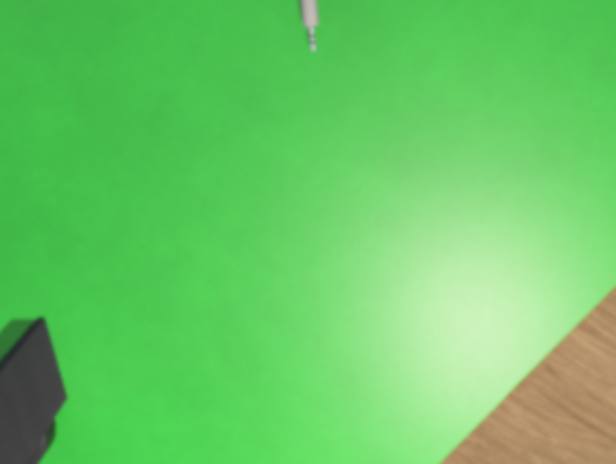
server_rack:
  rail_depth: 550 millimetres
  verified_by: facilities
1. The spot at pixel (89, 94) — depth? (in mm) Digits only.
388
